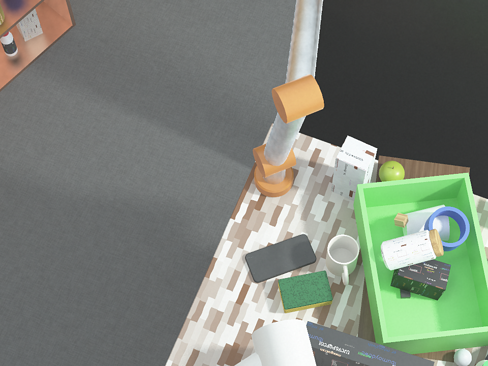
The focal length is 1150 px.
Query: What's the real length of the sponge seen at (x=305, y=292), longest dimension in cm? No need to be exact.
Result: 11
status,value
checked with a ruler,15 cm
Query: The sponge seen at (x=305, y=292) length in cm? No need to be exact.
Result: 15
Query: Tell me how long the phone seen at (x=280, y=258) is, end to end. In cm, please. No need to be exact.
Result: 20
